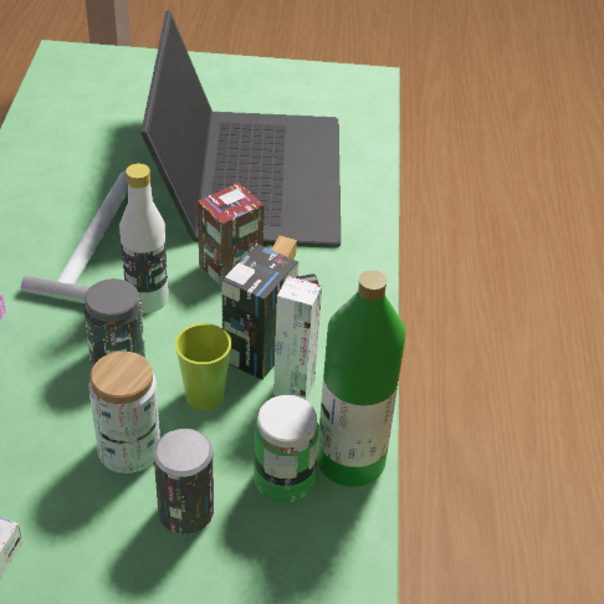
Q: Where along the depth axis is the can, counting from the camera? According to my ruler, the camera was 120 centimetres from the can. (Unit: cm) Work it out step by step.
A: Depth ≈ 120.0 cm (from the question)
So the depth is 120.0 cm.
